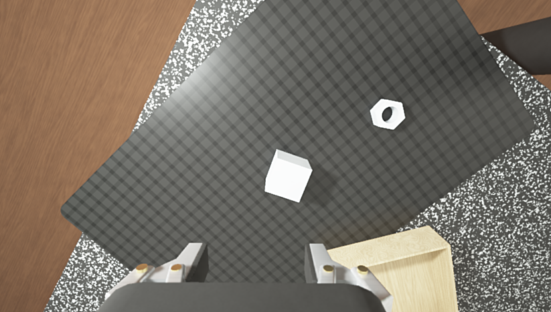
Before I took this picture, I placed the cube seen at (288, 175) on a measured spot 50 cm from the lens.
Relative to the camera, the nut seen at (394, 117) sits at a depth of 53 cm.
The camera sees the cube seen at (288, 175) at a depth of 50 cm.
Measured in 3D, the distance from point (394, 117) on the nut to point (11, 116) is 217 cm.
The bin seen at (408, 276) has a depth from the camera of 64 cm.
